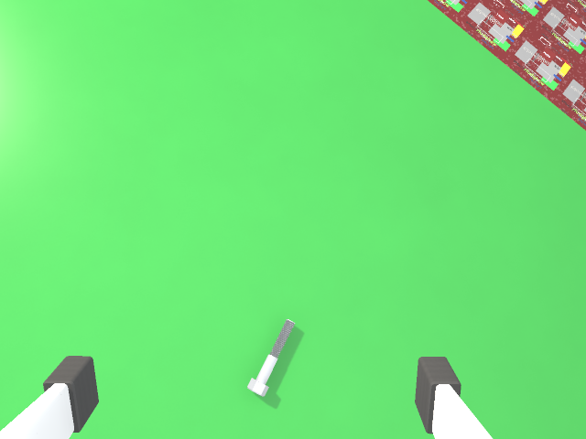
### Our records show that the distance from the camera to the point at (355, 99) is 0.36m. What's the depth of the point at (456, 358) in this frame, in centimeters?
31.8 centimeters.

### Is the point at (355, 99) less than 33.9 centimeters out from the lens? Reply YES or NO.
NO.

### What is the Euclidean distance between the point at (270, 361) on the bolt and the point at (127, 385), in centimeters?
8.7 centimeters.

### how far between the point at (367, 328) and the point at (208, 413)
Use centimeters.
11.6 centimeters.

